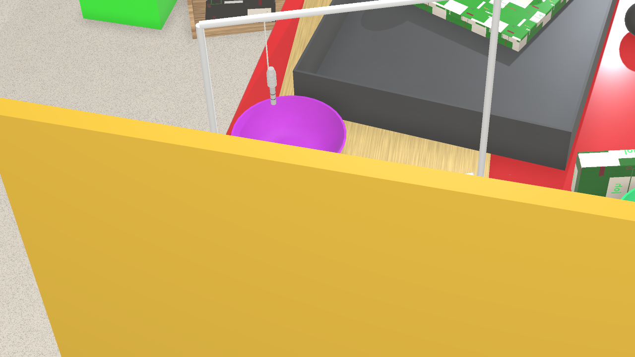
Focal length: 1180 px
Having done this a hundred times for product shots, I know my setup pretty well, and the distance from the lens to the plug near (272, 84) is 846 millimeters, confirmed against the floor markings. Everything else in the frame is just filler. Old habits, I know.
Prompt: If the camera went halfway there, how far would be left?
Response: It works out to 423 millimeters.

